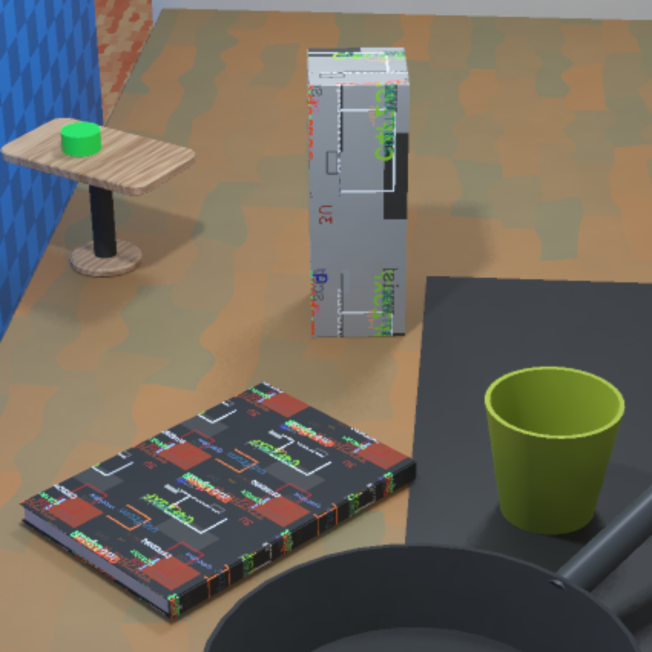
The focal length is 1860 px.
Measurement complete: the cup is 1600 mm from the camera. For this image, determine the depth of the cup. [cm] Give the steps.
Depth ~ 160.0 cm (given)
There's nothing to calculate: the depth is 160.0 cm.
